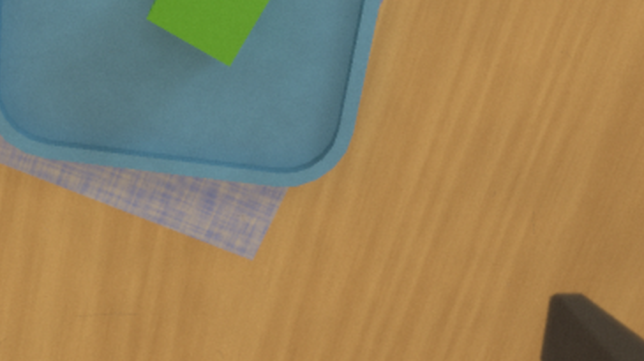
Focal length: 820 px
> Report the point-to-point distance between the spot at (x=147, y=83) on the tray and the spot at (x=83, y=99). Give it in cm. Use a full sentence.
Measured in 3D, the distance from the spot at (x=147, y=83) on the tray to the spot at (x=83, y=99) is 3.1 centimeters.
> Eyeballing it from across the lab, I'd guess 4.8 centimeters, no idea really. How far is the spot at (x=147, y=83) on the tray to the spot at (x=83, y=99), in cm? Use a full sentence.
In the real scene, the spot at (x=147, y=83) on the tray and the spot at (x=83, y=99) are separated by 3.1 centimeters, point to point.
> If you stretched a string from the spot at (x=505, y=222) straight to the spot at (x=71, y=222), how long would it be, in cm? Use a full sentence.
As the crow flies, the spot at (x=505, y=222) to the spot at (x=71, y=222) is 21.9 centimeters.
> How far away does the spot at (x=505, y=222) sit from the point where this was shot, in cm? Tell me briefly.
The scene depth at the spot at (x=505, y=222) is 42.7 centimeters.
